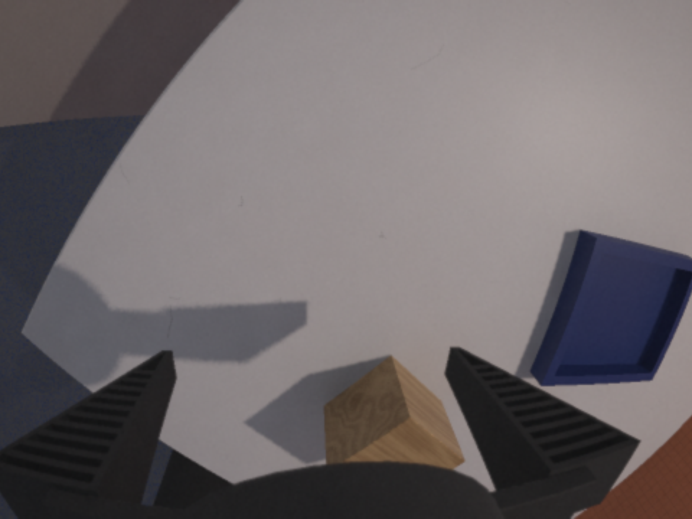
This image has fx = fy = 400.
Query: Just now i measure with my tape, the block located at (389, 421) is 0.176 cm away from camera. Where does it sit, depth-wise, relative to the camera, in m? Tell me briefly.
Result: That 0.176 cm doesn't fit this picture. I'd estimate 0.176 m.
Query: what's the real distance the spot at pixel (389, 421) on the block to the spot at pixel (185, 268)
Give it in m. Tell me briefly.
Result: 0.126 m or so.
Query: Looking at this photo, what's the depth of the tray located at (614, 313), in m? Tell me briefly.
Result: 0.222 m from the camera.
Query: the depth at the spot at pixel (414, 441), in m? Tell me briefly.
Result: The camera is 0.175 m from the spot at pixel (414, 441).
